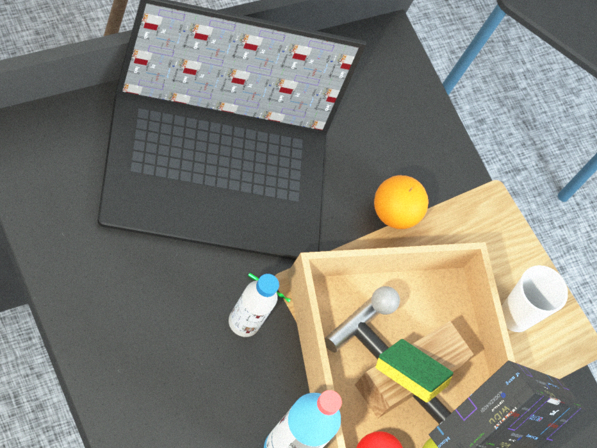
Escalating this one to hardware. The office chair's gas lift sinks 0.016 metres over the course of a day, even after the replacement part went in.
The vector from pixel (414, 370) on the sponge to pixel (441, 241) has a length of 0.29 metres.
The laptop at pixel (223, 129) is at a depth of 2.28 metres.
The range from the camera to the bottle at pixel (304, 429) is 1.94 metres.
